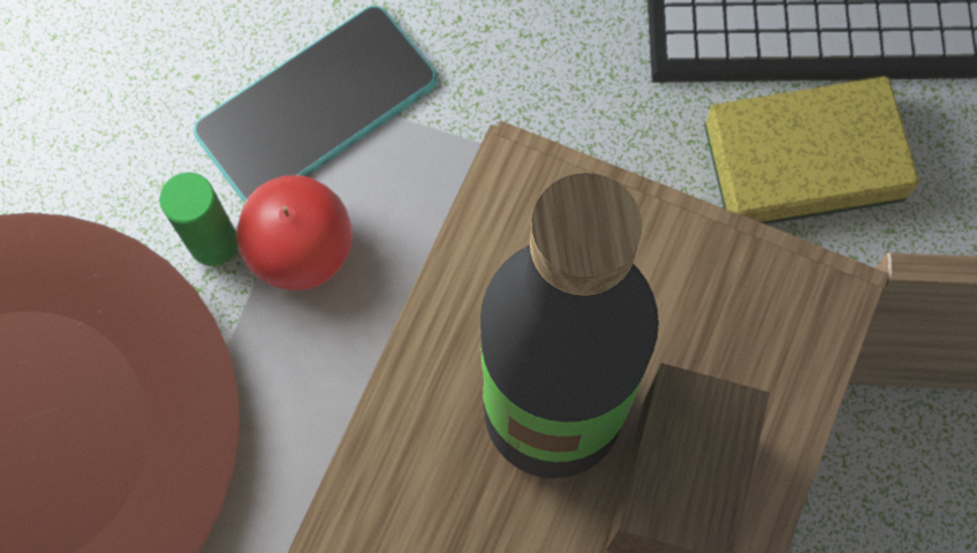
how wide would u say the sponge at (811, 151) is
Approximately 7.5 cm.
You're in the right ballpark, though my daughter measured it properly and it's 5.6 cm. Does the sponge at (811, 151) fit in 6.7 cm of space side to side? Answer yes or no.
Yes.
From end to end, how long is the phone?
Approximately 10.7 cm.
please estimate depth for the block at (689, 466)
Approximately 38.4 cm.
